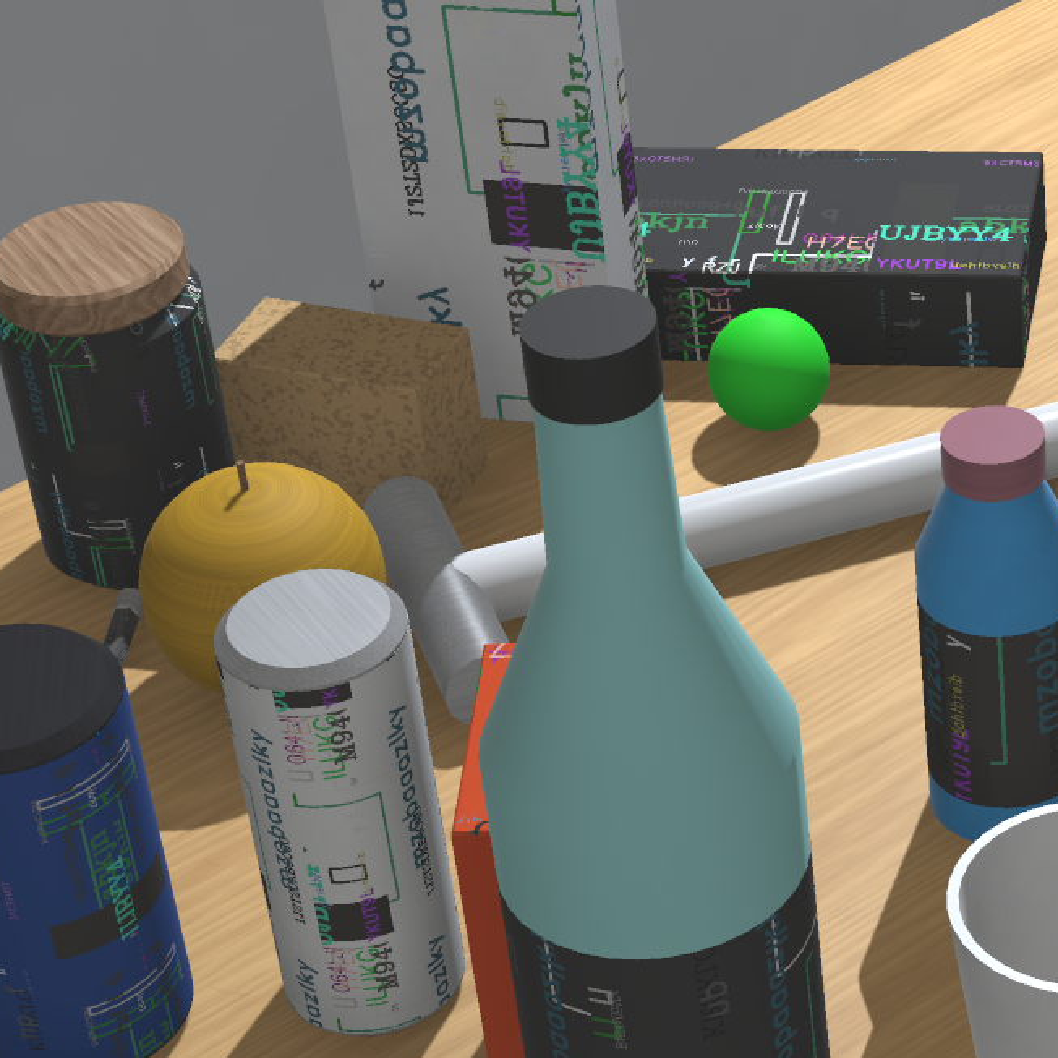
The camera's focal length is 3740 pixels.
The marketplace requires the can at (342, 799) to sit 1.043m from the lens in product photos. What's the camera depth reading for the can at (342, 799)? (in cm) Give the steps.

True size: about 13.9 cm
Edge pixels: (300, 571), (378, 1034)
Size in the image = sqrt((378 - 300)^2 + (1034 - 571)^2) = 470 px
Depth = focal length * true size / size in the image = 3740 * 13.9 / 470 = 110.6 cm
